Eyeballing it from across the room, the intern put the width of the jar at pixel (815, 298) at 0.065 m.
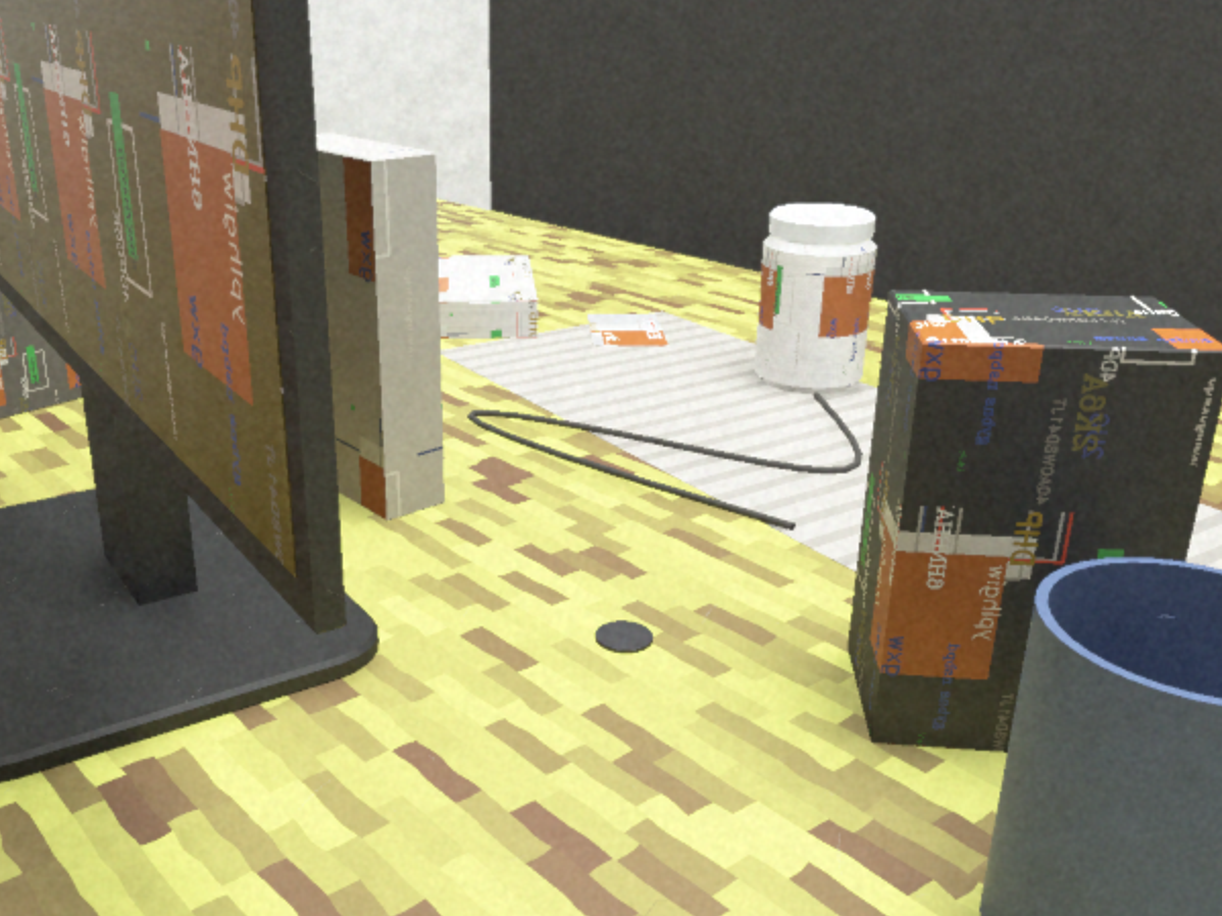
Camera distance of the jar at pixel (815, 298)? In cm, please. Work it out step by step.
True size ≈ 6.7 cm
Edges: (759, 294), (869, 303)
Size in the image = √((869 - 759)² + (303 - 294)²) = 110 px
Focal length ≈ 1220 px
Distance from the camera = focal length × true size / size in the image = 1220 × 6.7 / 110 = 74.3 cm
